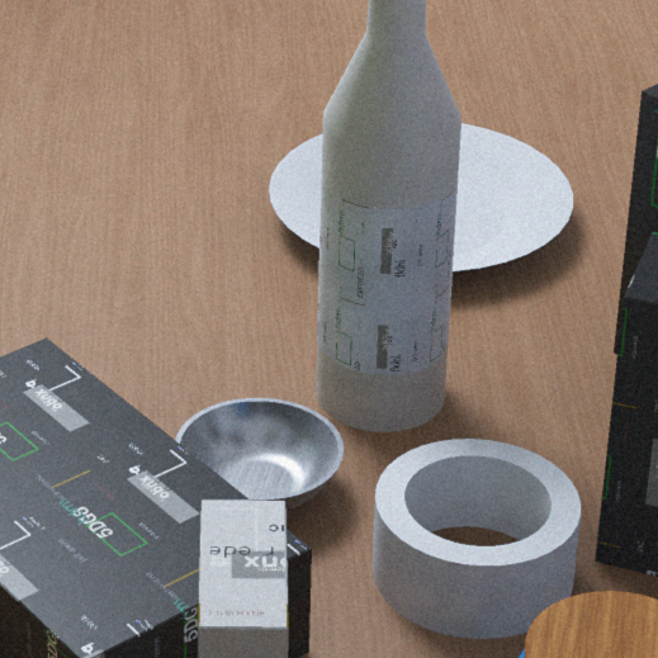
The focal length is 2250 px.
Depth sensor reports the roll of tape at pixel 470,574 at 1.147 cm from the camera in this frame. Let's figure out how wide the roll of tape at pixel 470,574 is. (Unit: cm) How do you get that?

1.147 cm can't be right, so I'll go by the picture.
Distance from the camera ≈ 114.7 cm
Edge pixels: (374, 532), (575, 545)
Apparent size = √((575 - 374)² + (545 - 532)²) = 201 px
Actual size = distance from the camera × apparent size / focal length = 114.7 × 201 / 2250 = 10.2 cm
